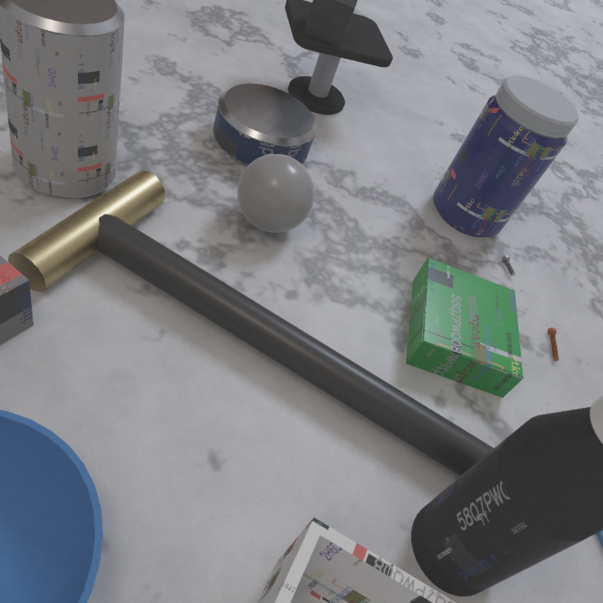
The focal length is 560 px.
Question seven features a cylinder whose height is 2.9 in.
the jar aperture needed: 2.7 in
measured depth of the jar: 17.3 in
